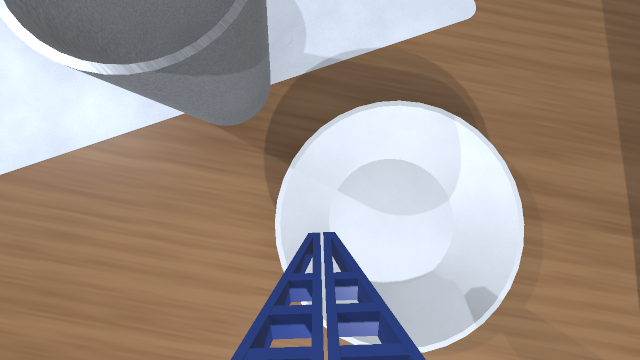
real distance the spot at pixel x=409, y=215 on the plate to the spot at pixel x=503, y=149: 8 cm
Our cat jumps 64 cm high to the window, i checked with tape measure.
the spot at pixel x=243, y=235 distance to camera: 18 cm
